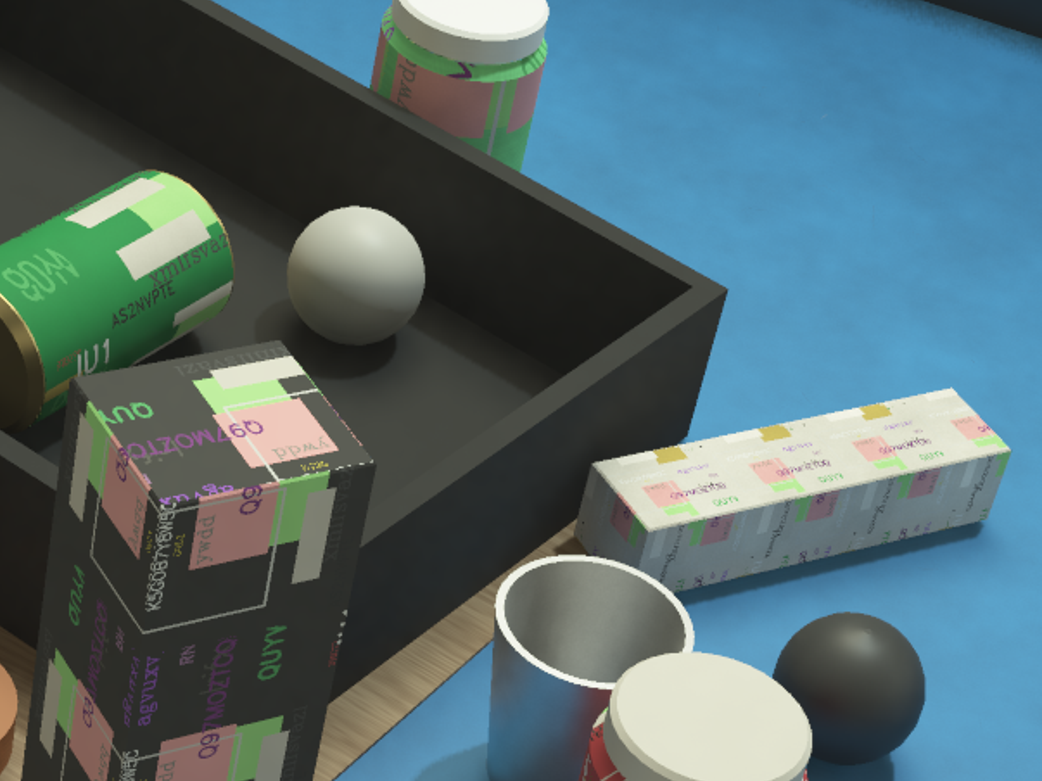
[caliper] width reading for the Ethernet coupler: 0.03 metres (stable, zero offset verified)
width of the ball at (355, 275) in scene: 0.06 metres.
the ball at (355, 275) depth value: 1.32 metres.
